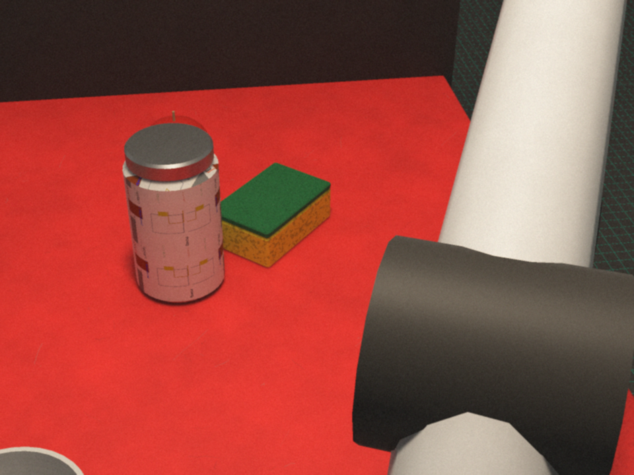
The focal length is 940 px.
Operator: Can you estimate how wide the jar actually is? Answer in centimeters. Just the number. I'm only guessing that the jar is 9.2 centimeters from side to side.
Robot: 7.3
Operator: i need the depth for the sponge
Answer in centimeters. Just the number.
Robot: 82.5
